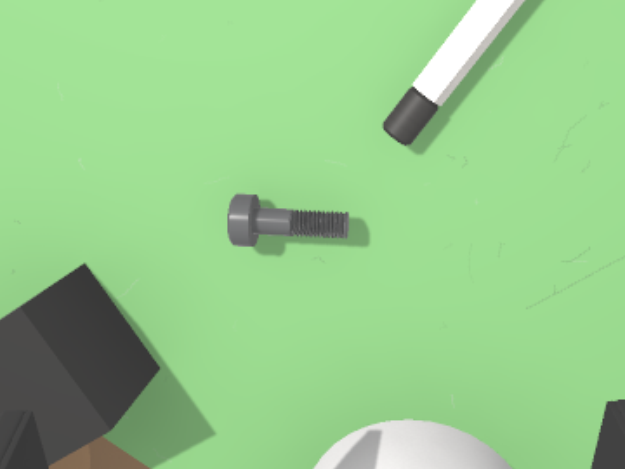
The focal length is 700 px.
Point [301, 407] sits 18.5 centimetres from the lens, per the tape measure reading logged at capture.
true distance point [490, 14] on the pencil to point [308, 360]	9.4 centimetres.
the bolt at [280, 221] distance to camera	16.2 centimetres.
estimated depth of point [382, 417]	18.2 centimetres.
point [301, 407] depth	18.5 centimetres.
